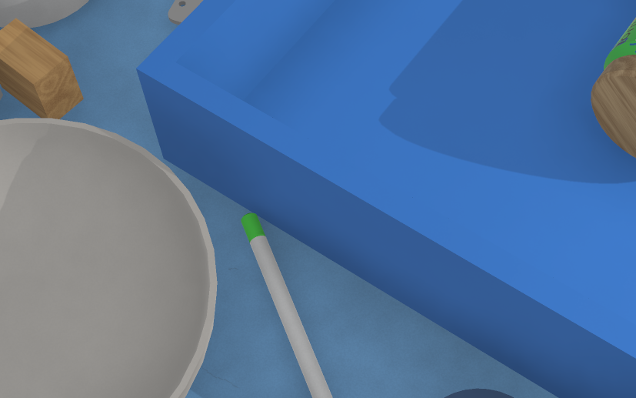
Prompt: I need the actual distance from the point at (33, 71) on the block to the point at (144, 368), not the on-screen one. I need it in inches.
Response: About 6.5 inches apart.

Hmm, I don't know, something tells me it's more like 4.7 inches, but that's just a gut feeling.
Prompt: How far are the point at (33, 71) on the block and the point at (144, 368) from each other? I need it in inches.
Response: They're about 6.5 inches apart.

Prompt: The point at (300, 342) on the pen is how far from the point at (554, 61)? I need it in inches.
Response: About 8.3 inches.

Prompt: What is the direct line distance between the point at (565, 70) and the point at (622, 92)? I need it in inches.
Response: approx 2.9 inches

